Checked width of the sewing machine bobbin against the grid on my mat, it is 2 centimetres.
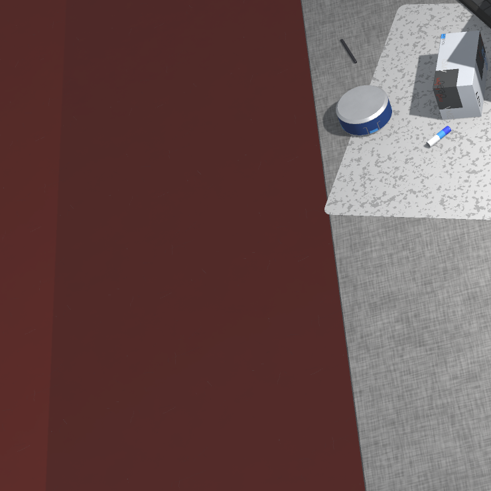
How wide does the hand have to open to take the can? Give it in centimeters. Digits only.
8
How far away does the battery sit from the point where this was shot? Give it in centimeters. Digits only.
230
